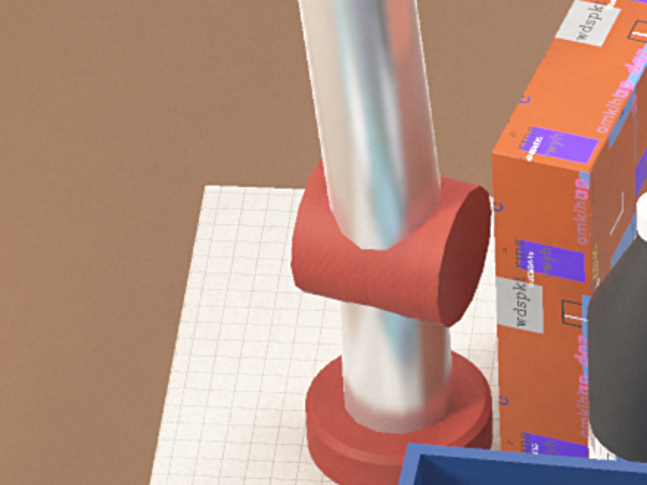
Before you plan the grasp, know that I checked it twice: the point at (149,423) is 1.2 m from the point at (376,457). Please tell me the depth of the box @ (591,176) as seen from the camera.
That's 4.61 m.
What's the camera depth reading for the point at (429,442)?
That's 4.83 m.
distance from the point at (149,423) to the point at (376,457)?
I get 1.2 m.
